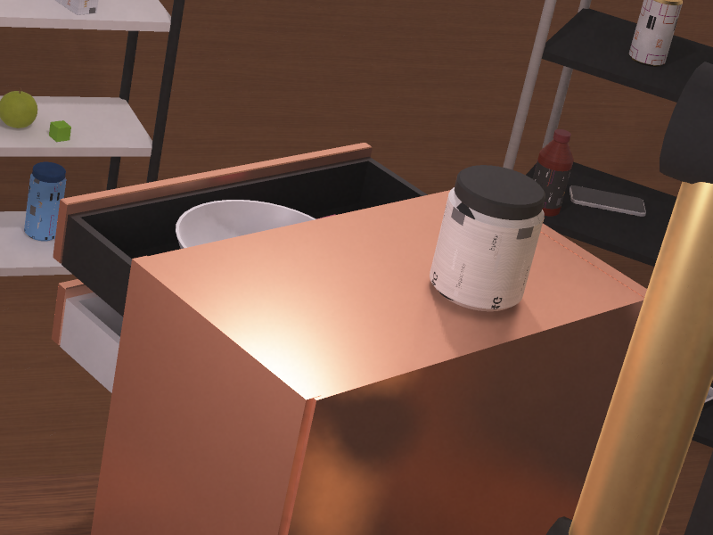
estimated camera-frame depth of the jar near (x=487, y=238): 4.9 feet
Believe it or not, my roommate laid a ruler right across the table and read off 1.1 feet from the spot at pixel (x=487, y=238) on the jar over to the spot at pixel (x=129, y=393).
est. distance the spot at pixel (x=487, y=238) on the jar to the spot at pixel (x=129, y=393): 1.1 feet
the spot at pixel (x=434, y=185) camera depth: 13.1 feet
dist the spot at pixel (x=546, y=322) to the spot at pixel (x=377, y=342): 0.6 feet
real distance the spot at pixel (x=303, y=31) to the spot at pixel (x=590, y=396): 10.4 feet
